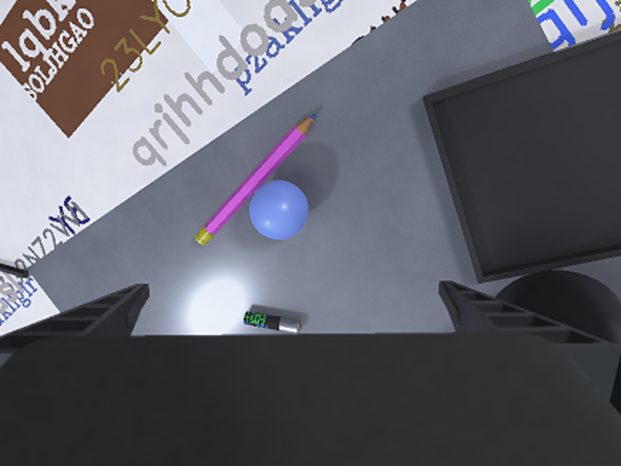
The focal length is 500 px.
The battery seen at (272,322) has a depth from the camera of 39 cm.
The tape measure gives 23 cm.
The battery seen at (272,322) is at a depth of 23 cm.
